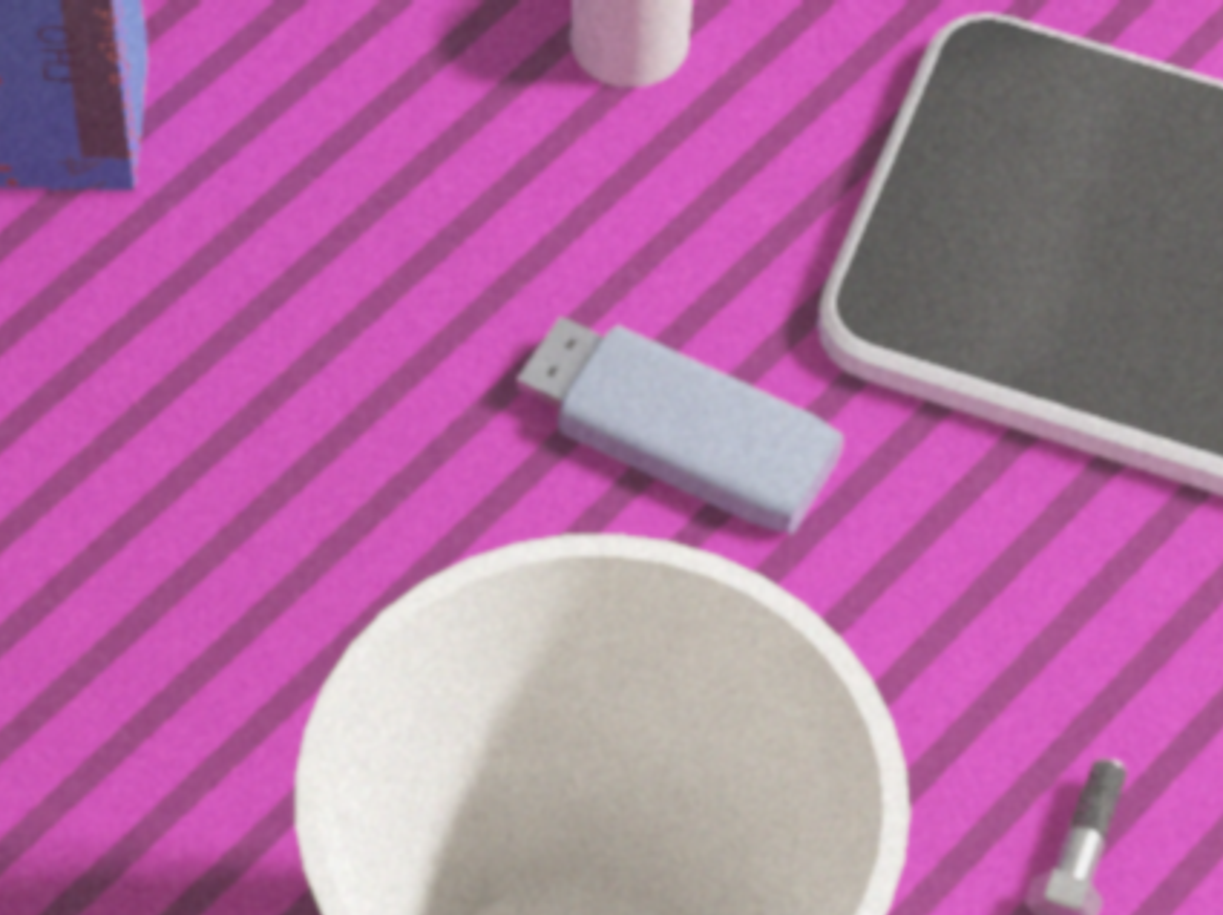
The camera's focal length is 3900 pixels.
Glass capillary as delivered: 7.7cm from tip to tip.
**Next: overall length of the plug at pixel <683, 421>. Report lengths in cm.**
About 5.1cm.

